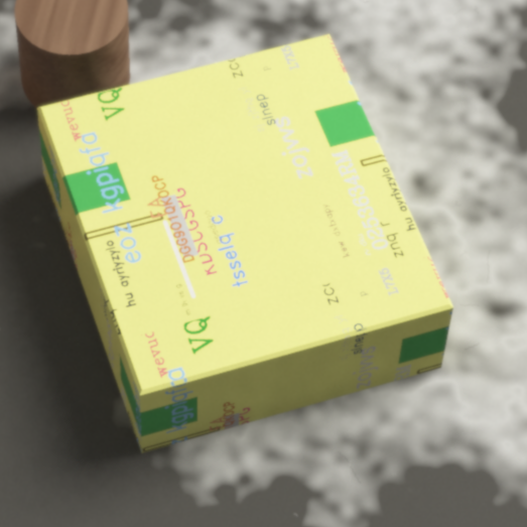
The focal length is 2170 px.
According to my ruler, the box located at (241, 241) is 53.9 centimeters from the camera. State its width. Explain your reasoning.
Depth ≈ 53.9 cm (given)
Edge pixels: (82, 282), (400, 192)
Size in the image = √((400 − 82)² + (282 − 192)²) = 330 px
Actual size = depth × size in the image ÷ focal length = 53.9 × 330 ÷ 2170 = 8.2 cm
